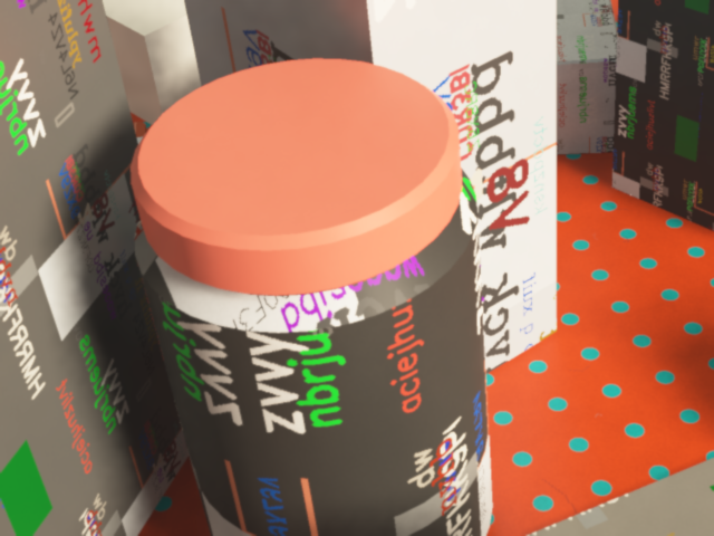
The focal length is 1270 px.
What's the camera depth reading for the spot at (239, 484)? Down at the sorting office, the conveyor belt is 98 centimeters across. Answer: Approx. 28.4 centimeters
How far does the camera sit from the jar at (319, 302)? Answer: Approx. 24.8 centimeters
